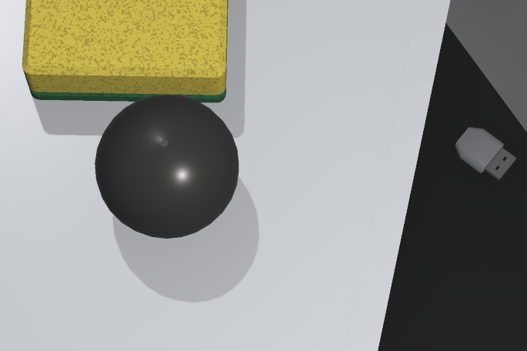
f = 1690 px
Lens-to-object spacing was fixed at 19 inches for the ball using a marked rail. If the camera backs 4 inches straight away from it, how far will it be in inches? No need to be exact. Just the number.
23
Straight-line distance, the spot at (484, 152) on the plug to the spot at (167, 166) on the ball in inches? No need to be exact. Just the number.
15
